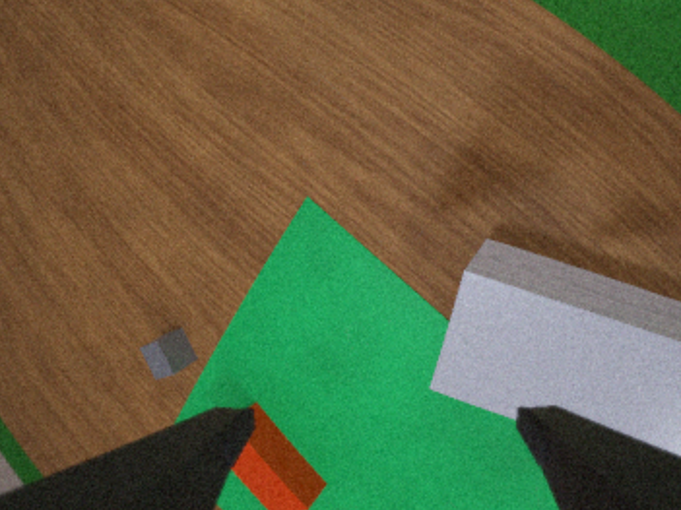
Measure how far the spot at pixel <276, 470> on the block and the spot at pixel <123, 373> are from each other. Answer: 193 mm
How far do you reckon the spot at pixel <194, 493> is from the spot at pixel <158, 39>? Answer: 293 mm
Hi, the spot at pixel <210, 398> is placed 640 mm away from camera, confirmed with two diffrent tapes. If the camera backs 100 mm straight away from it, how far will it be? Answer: 740 mm
